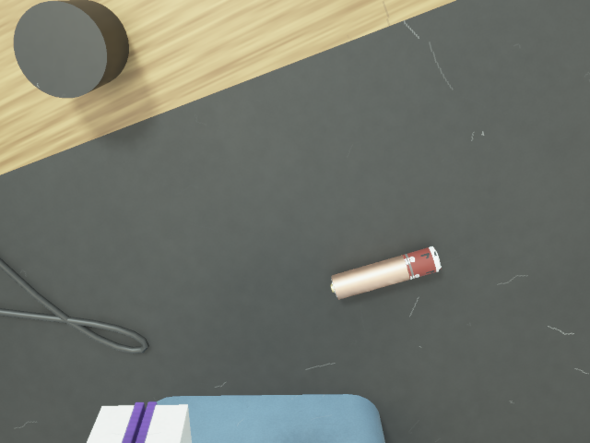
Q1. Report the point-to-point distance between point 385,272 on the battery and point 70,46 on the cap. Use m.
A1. About 0.143 meters.

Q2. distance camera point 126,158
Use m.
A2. About 0.218 meters.

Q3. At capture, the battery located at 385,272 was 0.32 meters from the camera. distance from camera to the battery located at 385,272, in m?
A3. 0.32 meters.

